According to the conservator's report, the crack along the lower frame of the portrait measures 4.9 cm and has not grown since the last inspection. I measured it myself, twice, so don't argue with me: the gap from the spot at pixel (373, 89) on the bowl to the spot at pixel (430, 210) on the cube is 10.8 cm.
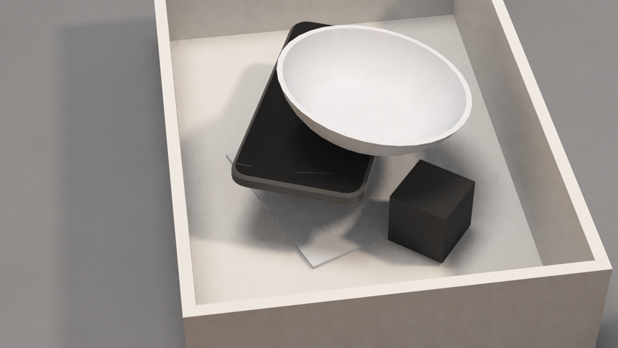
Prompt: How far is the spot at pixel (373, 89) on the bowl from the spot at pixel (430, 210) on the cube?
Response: 10.8 cm

